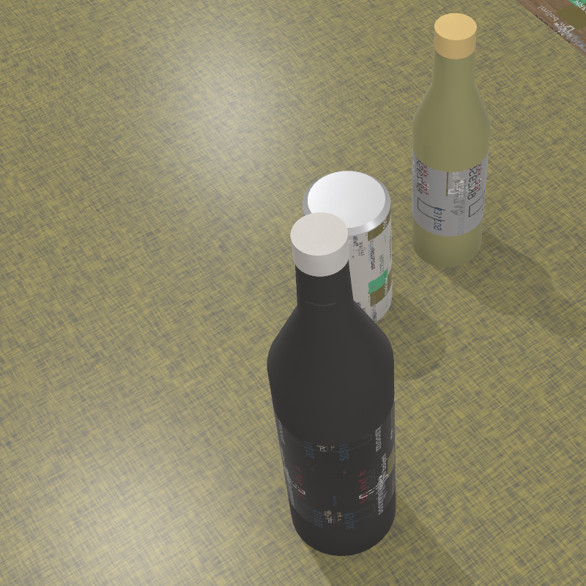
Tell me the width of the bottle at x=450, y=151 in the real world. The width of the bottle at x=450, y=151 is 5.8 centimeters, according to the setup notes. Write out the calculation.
Actual span ≈ 5.8 cm, as given
So the width is 5.8 cm.
